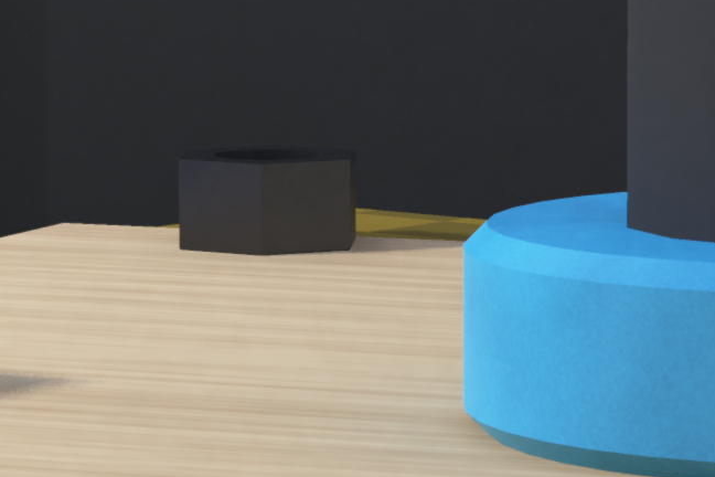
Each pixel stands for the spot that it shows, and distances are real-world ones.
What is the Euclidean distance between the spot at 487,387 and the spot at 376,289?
209 mm
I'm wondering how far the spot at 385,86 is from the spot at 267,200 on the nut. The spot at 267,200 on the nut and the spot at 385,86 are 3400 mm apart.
3400 mm
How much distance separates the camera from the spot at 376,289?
995 mm
